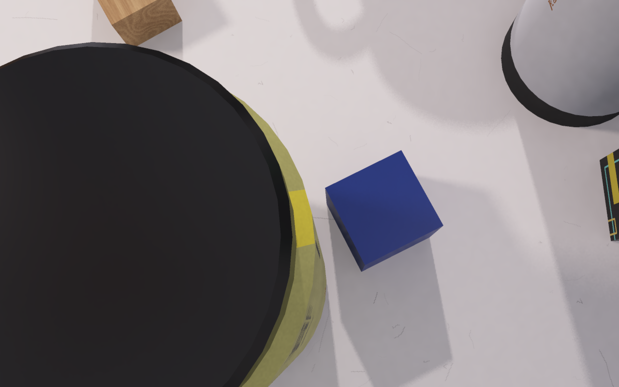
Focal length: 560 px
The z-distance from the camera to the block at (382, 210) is 22 centimetres.
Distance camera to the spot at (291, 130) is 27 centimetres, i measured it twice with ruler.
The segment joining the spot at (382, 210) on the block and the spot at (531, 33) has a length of 10 centimetres.
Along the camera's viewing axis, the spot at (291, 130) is 27 centimetres out.
